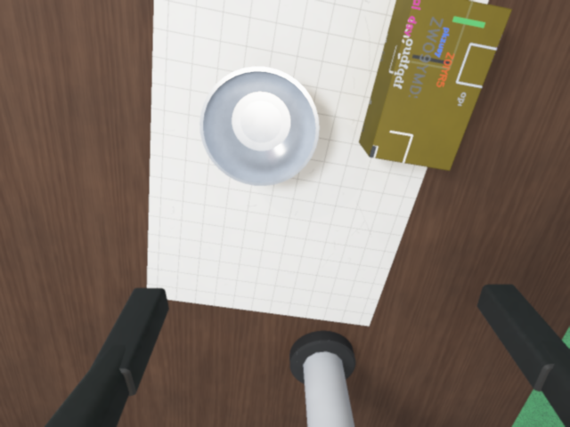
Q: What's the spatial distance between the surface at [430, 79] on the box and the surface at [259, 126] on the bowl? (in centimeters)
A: About 16.3 centimeters, straight-line.
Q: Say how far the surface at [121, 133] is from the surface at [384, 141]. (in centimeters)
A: Estimated: 26.2 centimeters.
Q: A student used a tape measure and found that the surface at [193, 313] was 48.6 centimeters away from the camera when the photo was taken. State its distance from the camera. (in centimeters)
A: You said it's 48.6 centimeters.
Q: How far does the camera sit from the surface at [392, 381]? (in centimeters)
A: Depth: 54.7 centimeters.
